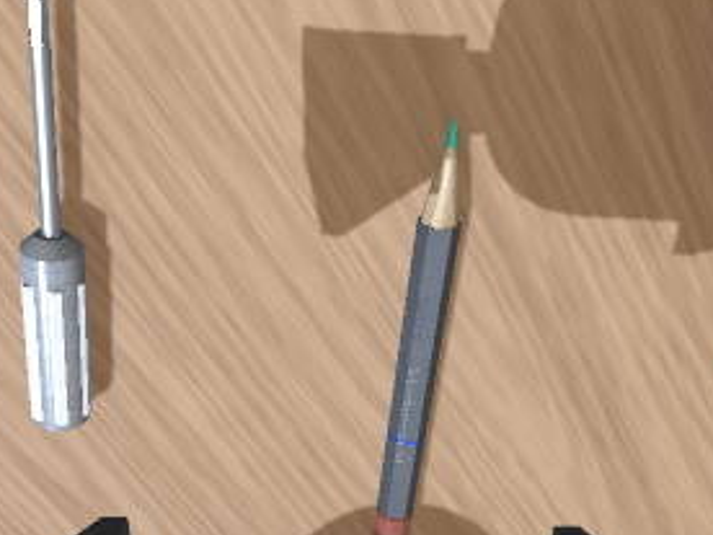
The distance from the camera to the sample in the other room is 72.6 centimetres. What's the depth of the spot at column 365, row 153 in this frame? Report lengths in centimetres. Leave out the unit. 17.9
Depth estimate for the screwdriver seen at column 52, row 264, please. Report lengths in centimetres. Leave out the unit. 17.9
